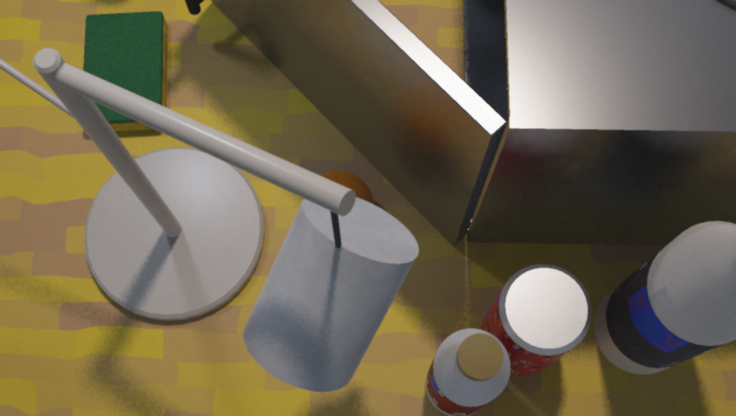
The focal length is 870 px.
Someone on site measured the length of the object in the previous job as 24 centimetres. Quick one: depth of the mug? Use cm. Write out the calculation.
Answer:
Real size ~ 11.4 cm
Endpoints: (283, 381), (371, 204)
Size in pixels = sqrt((371 - 283)**2 + (381 - 204)**2) = 198 px
Depth = focal length * real size / size in pixels = 870 * 11.4 / 198 = 50.1 cm
